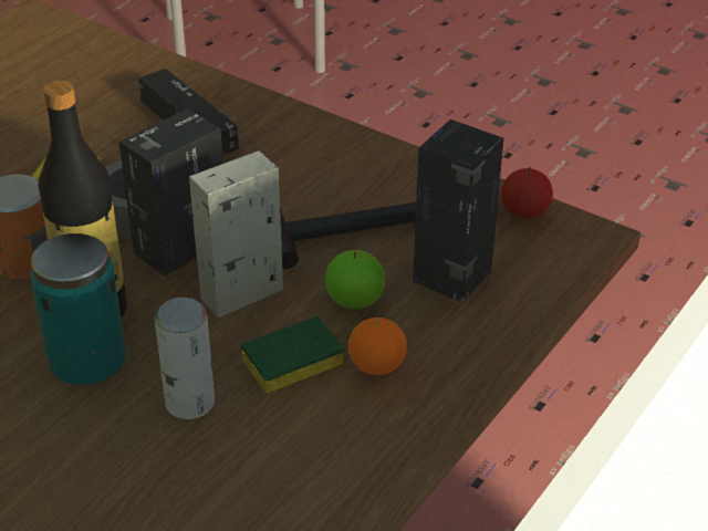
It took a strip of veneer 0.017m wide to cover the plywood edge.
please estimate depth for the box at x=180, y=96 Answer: 1.8m
